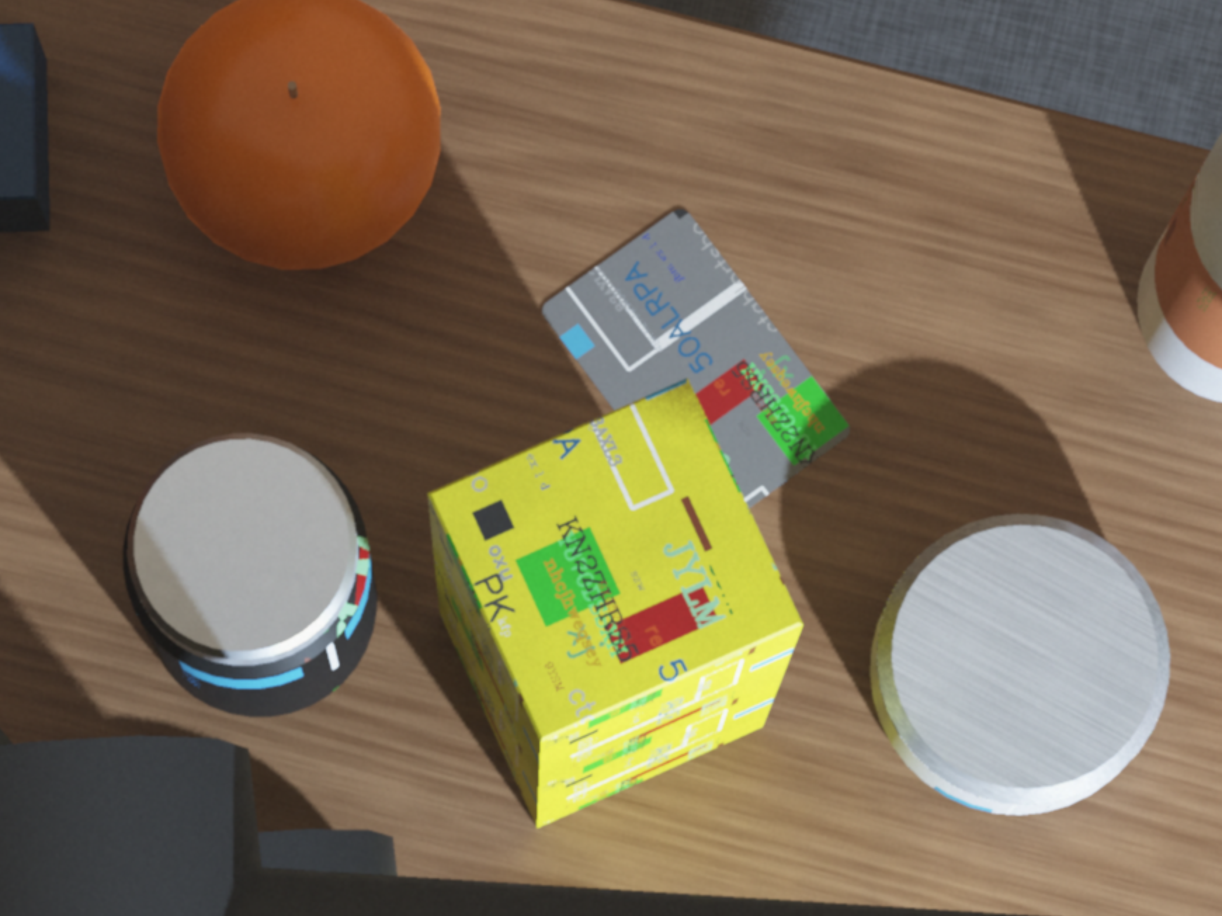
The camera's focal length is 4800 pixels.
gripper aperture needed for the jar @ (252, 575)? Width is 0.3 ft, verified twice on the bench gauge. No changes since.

In reality, the jar @ (252, 575) is 0.3 ft wide.

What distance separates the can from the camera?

In camera coordinates, the can has a depth of 6.3 ft.

